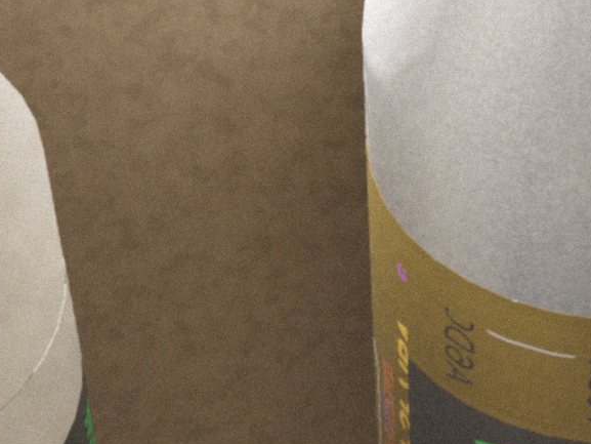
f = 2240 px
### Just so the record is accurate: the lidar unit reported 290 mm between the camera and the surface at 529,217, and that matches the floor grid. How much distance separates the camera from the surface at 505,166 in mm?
287

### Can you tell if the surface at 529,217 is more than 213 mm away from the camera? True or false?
True

